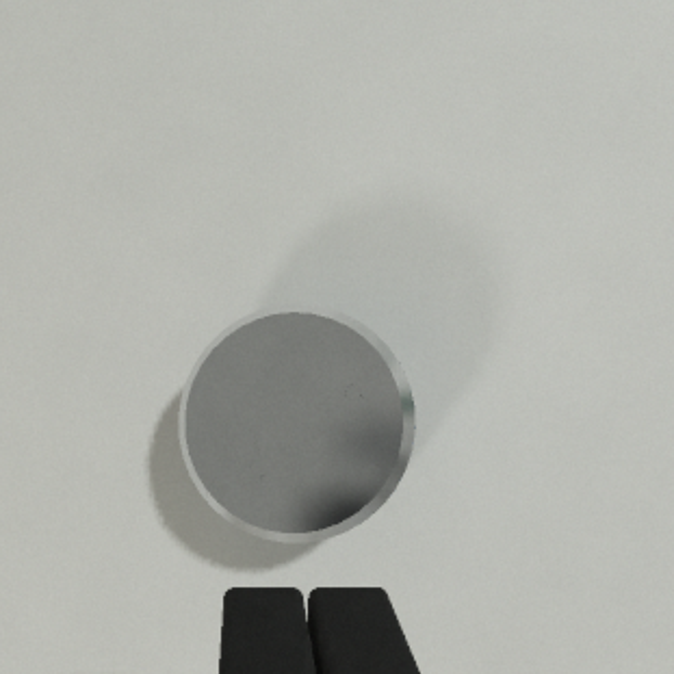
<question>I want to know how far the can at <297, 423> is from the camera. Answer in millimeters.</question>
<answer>190</answer>
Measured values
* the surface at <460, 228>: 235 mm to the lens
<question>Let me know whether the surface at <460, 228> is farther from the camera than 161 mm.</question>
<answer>Yes</answer>
